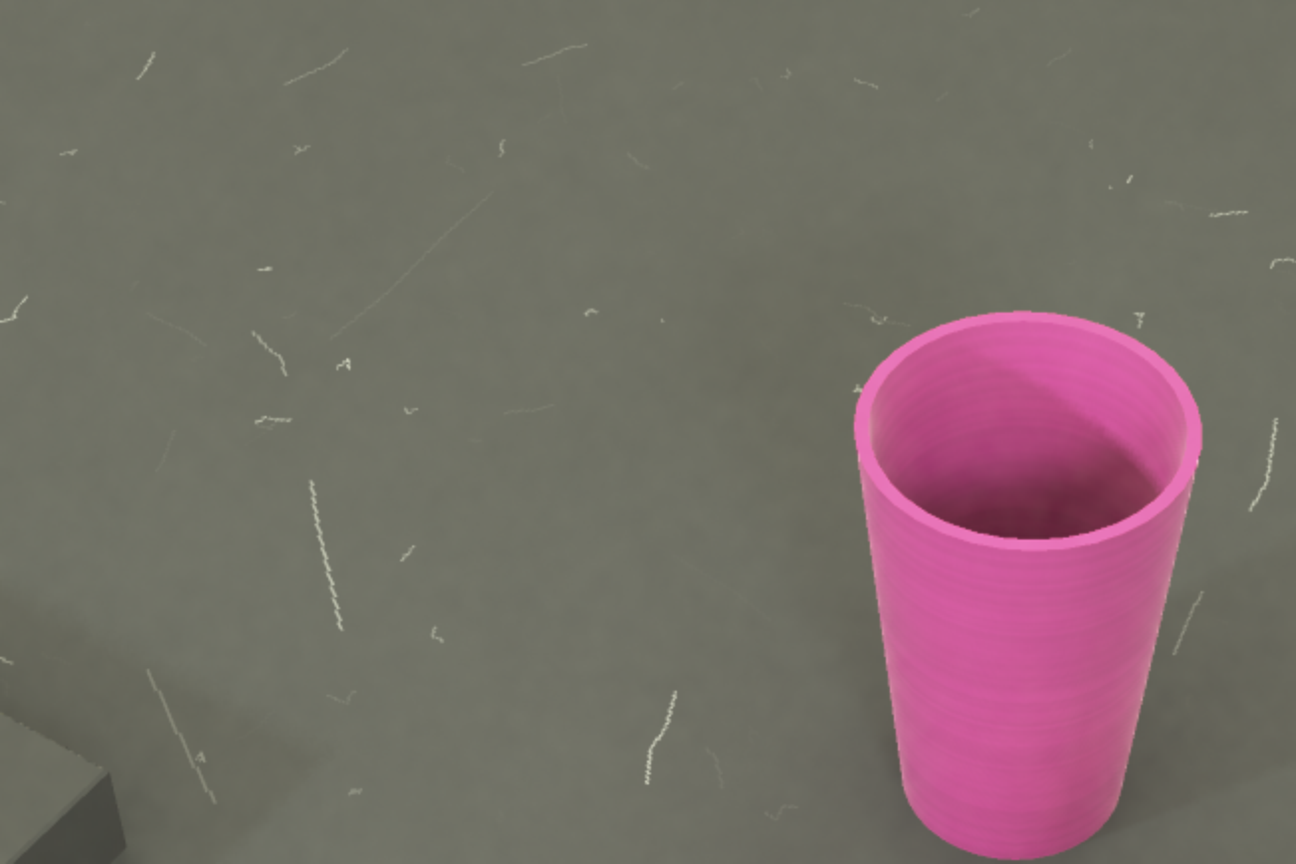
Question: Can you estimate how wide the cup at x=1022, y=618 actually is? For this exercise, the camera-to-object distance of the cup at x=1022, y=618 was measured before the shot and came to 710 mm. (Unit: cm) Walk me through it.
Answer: Distance from the camera ≈ 71.0 cm (from the question)
Edge pixels: (878, 604), (1174, 563)
Apparent size = √((1174 − 878)² + (604 − 563)²) = 299 px
Focal length ≈ 3410 px
True size = distance from the camera × apparent size ÷ focal length = 71.0 × 299 ÷ 3410 = 6.2 cm
